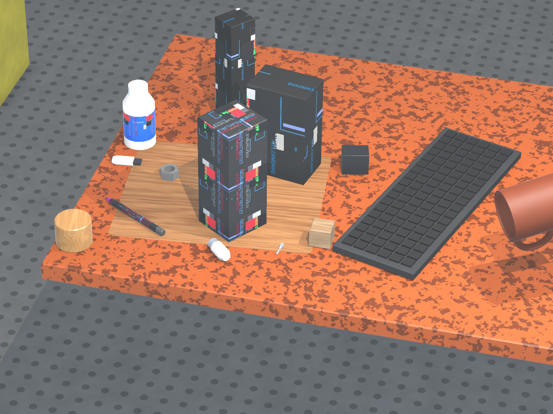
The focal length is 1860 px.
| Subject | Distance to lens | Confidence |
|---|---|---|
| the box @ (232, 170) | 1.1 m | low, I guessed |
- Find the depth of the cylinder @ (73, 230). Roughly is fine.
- 2.6 m from the camera.
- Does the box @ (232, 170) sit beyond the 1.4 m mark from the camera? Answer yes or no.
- yes
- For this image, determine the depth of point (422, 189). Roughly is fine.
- Estimated at 2.8 m.
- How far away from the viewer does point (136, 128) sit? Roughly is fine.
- About 2.8 m from the camera.
